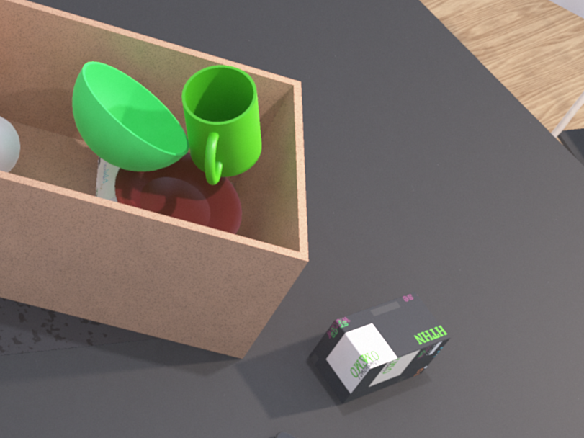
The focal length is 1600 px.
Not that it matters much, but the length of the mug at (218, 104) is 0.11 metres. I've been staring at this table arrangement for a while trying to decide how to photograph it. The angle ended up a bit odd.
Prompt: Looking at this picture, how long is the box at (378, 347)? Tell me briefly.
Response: 0.13 metres.

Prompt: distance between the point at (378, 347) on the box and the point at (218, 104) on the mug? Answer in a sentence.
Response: I get 0.29 metres.

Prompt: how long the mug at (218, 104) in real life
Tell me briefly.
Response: 0.11 metres end to end.

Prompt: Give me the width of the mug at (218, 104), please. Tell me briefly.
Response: 0.07 metres

